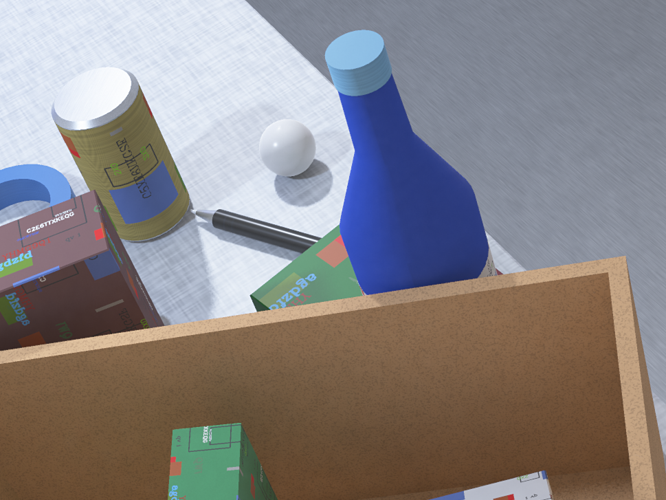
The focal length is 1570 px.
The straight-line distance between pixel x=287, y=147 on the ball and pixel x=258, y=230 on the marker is 6.8 cm.
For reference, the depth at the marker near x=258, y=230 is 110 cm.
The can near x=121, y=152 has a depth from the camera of 108.1 cm.
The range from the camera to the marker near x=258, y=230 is 110 cm.
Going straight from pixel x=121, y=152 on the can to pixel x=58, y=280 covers 23.4 cm.
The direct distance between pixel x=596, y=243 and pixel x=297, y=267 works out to 108.7 cm.
